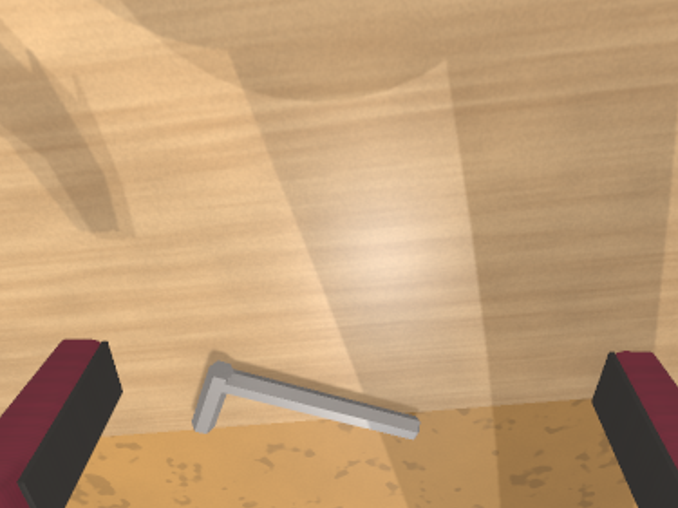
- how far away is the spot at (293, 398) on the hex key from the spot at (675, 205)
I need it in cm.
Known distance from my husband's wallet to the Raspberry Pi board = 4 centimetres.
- 10 centimetres
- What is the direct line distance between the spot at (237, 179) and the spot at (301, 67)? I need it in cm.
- 3 centimetres
